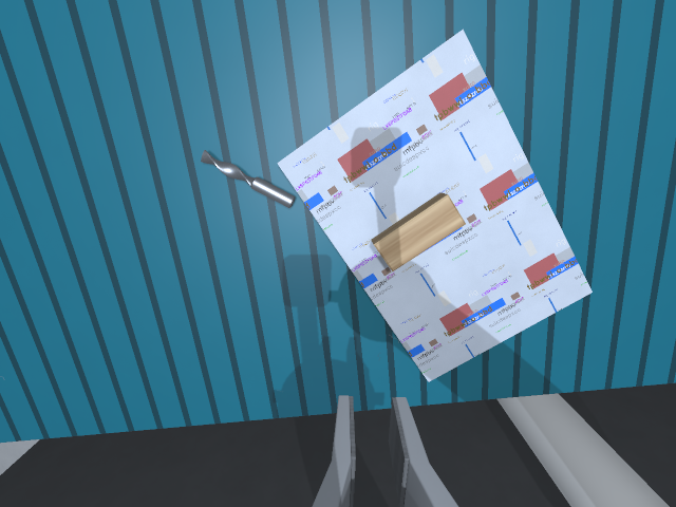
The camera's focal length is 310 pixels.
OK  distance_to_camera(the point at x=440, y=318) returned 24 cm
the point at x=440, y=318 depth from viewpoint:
24 cm
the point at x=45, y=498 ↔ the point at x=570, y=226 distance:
76 cm
